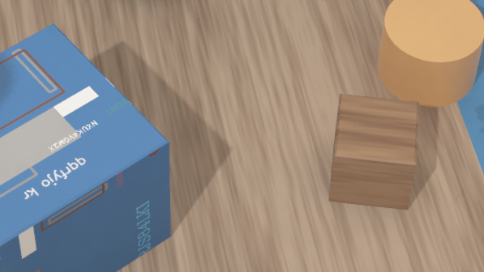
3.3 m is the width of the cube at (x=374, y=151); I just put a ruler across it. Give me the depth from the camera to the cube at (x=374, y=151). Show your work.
3.3 m can't be right, so I'll go by the picture.
Real size ≈ 3.3 cm
Edges: (333, 147), (416, 156)
Size in pixels = sqrt((416 - 333)^2 + (156 - 147)^2) = 83 px
Focal length ≈ 1520 px
Distance = focal length * real size / size in pixels = 1520 * 3.3 / 83 = 60.4 cm
